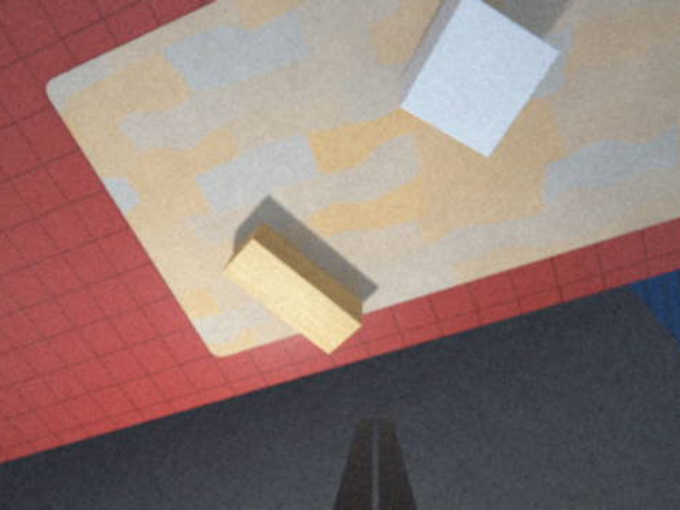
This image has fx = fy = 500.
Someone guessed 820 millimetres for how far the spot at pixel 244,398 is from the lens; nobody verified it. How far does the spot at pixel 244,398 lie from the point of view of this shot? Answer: 1038 millimetres
